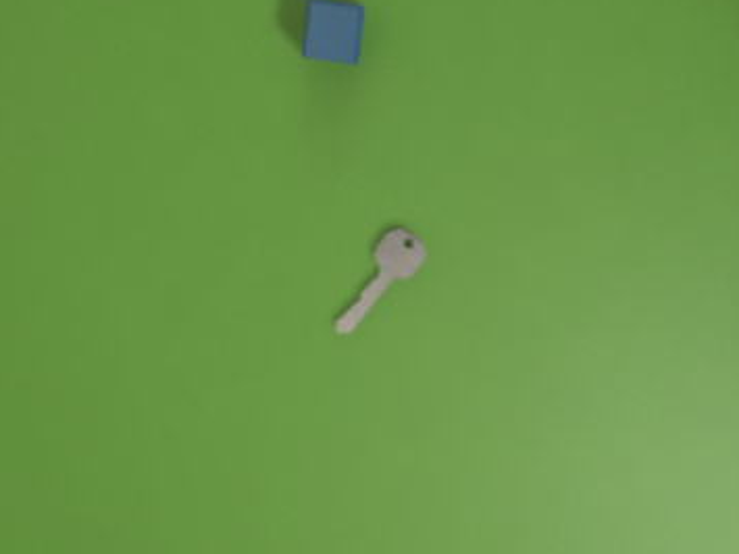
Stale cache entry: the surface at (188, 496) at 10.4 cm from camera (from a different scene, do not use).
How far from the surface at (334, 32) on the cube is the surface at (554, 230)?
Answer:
11.5 cm
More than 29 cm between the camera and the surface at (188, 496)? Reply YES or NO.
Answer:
YES
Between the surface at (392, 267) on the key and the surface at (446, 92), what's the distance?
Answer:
7.1 cm
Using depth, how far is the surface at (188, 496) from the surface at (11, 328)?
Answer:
10.1 cm
